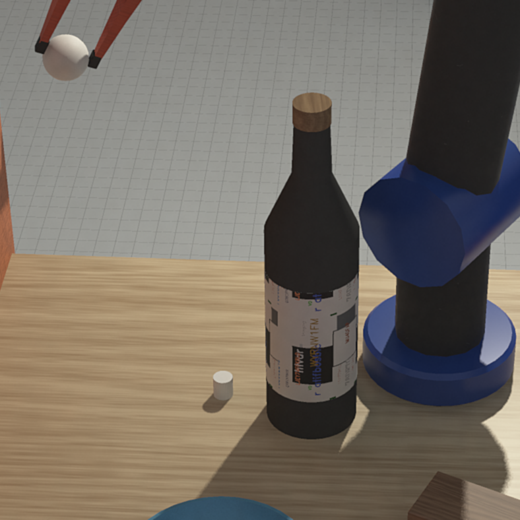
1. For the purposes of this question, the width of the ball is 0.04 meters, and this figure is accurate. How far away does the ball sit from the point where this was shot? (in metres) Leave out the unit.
1.78
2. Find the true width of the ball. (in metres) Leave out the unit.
0.04
